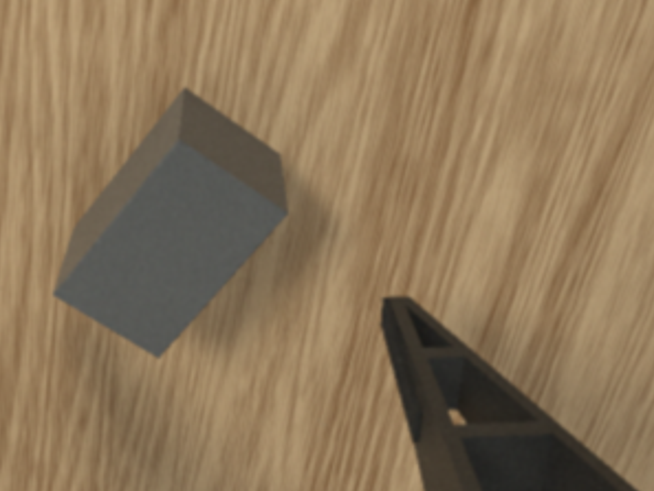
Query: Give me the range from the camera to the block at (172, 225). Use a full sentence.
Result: Relative to the camera, the block at (172, 225) sits at a depth of 172 mm.
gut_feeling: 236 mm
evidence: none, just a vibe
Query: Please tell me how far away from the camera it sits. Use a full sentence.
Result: The distance from the camera to the block at (172, 225) is 172 mm.
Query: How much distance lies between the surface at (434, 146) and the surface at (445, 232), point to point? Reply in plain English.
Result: Straight-line distance, the surface at (434, 146) to the surface at (445, 232): 23 mm.
